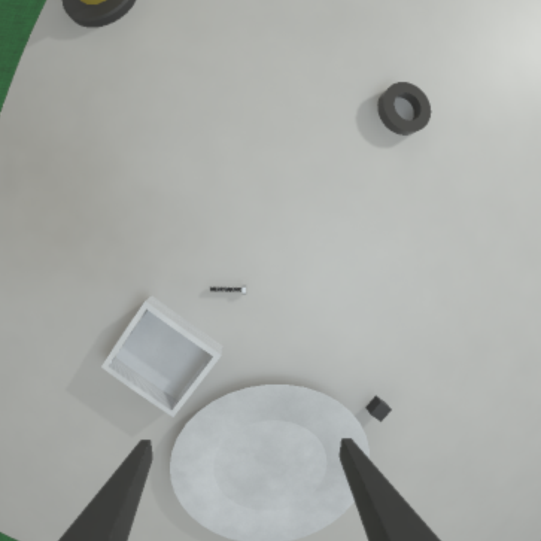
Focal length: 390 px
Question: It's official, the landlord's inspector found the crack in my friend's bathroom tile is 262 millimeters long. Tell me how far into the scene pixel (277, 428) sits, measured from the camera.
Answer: about 429 millimeters

